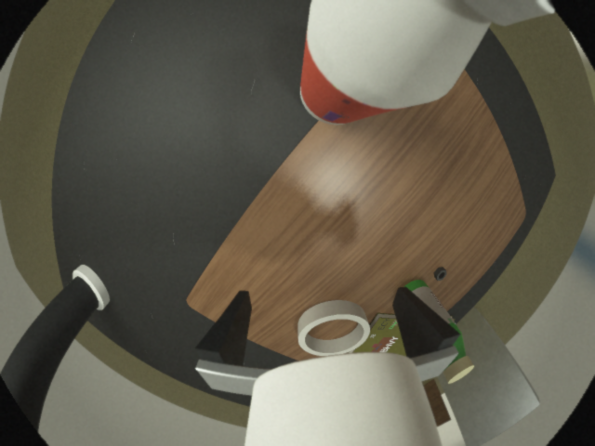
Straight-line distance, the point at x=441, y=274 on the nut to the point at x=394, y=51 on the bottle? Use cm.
Close to 27.7 cm.
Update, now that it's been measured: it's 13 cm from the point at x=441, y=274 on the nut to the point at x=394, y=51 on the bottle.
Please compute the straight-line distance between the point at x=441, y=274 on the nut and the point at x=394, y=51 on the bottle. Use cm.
According to the information above, 13 cm.
